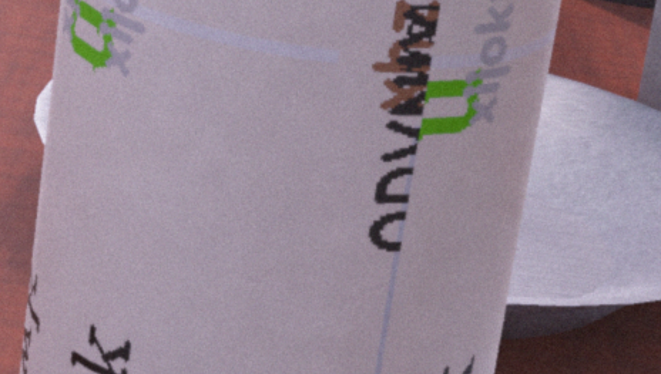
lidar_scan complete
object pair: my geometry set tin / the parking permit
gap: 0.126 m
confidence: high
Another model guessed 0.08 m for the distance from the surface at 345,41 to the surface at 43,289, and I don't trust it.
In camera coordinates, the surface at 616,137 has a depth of 0.533 m.
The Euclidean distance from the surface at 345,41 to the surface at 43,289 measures 0.061 m.
